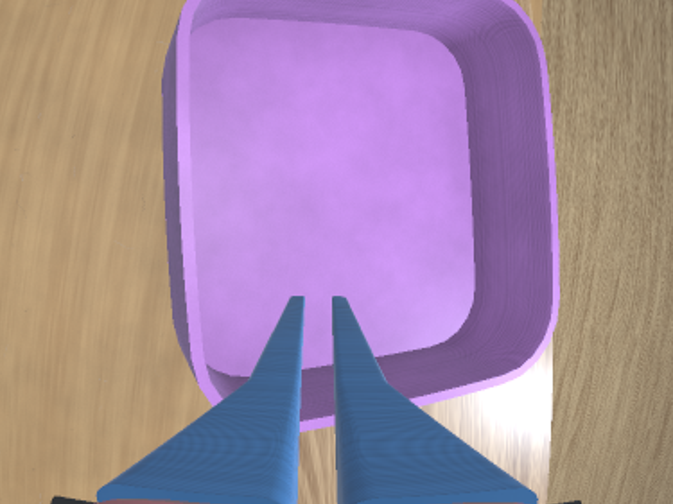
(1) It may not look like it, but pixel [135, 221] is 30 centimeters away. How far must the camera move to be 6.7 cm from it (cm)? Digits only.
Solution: 23.3
